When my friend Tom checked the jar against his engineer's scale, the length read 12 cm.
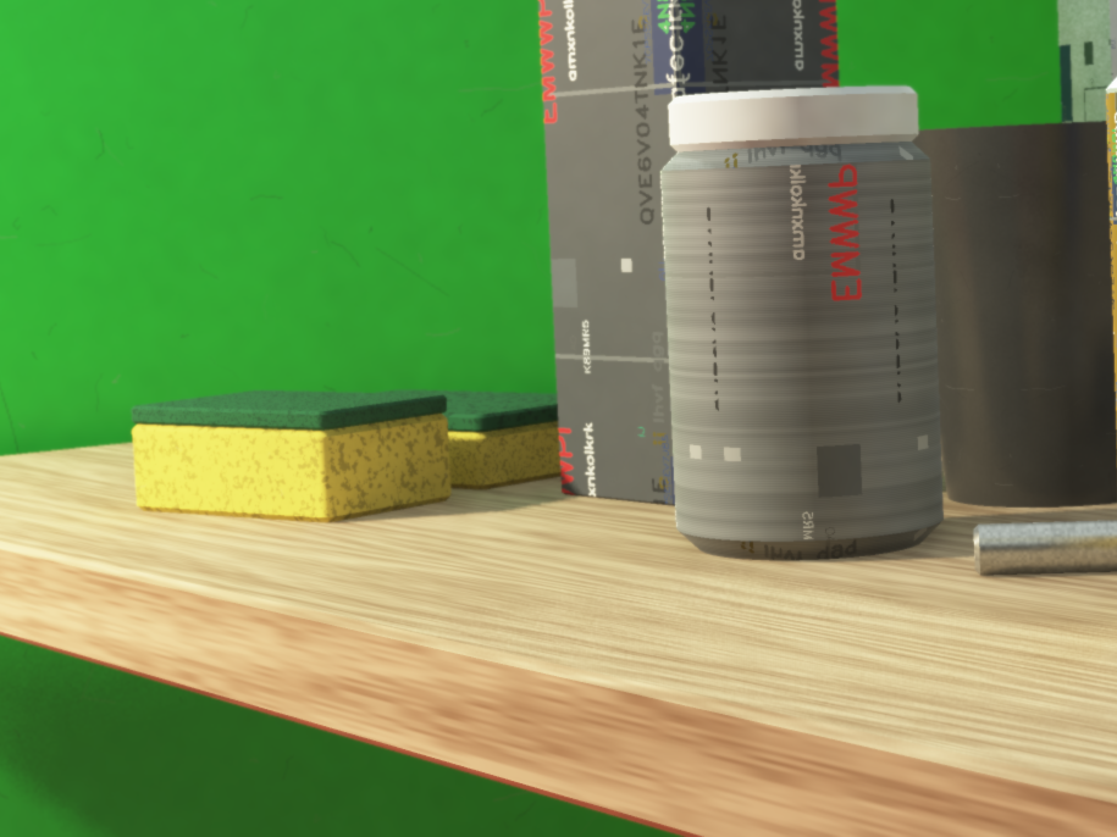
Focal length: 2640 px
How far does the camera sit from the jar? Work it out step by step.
Physical span = 12.0 cm (your figure)
Edges: (792, 90), (810, 559)
Span in the image = sqrt((810 - 792)^2 + (559 - 90)^2) = 469 px
Distance = focal length * physical span / span in the image = 2640 * 12.0 / 469 = 67.5 cm
